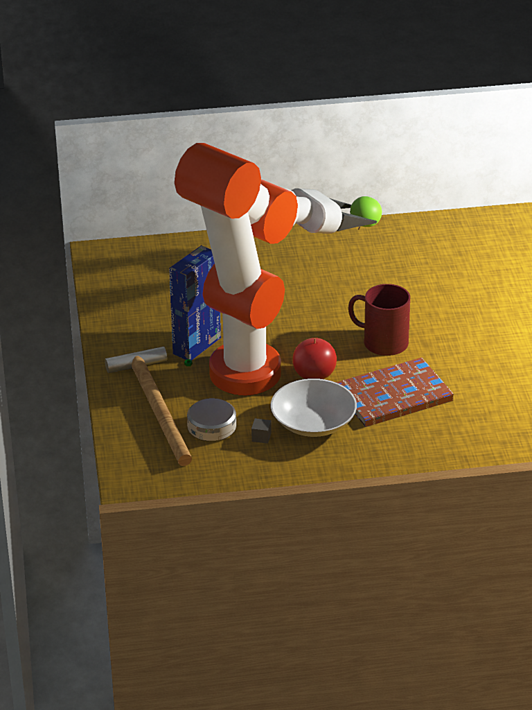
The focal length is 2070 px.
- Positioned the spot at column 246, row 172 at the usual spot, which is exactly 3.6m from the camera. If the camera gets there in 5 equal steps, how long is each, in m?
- 0.72m
